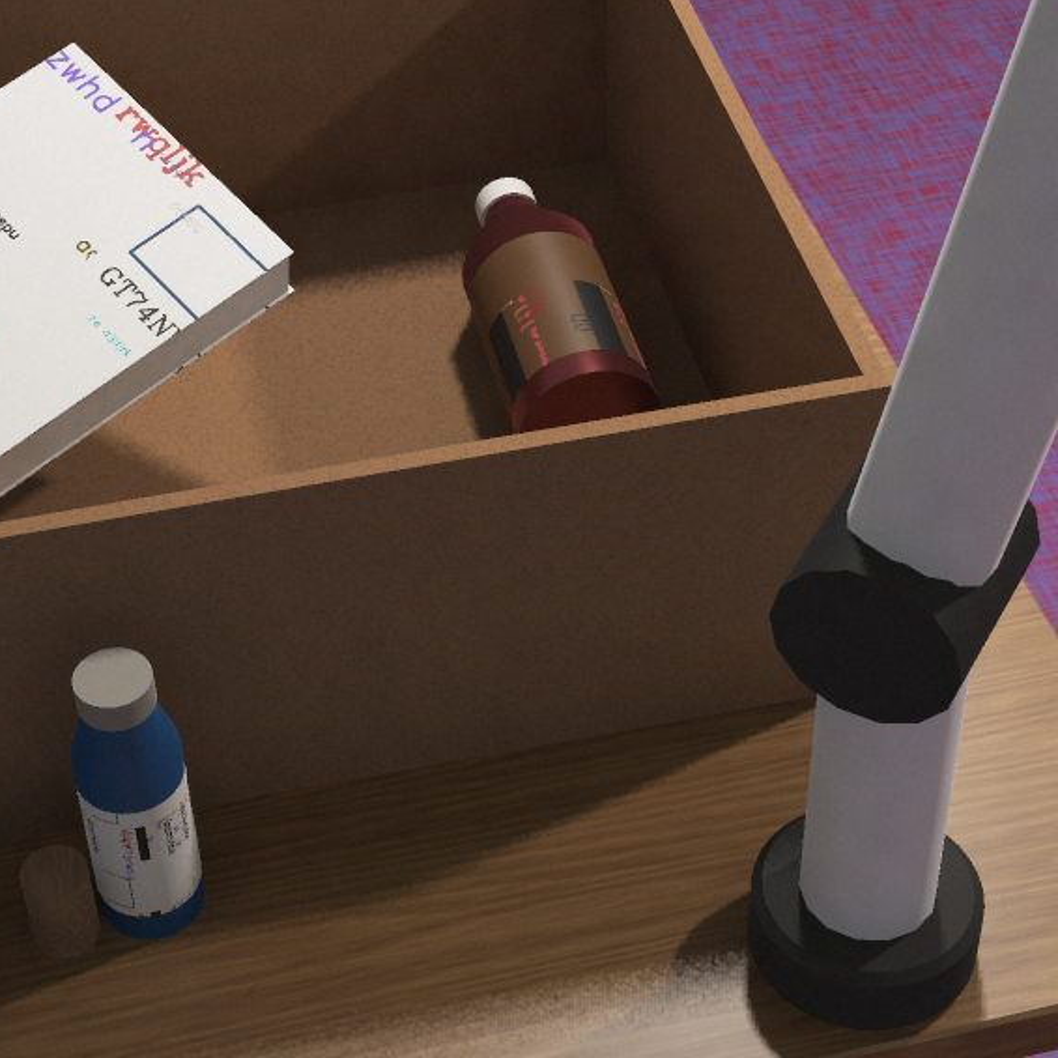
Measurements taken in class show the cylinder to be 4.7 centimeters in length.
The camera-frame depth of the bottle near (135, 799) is 100.2 centimeters.
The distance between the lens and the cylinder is 103.5 centimeters.
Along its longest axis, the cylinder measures 4.7 centimeters.
